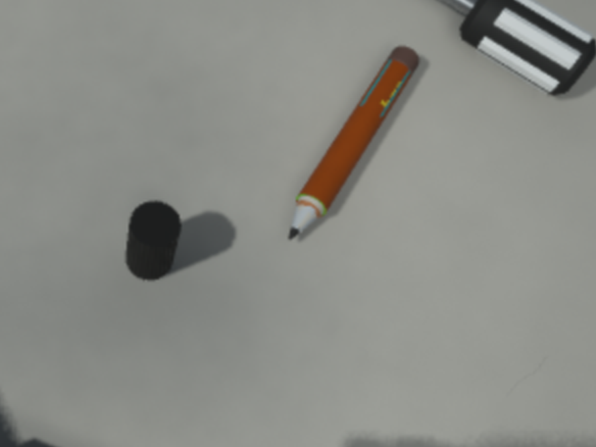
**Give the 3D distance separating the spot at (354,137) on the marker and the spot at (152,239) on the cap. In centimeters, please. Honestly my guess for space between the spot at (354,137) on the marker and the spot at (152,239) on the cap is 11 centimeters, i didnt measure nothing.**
8.7 centimeters

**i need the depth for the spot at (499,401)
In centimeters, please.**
26.7 centimeters

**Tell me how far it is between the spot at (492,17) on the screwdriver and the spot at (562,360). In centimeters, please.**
12.5 centimeters

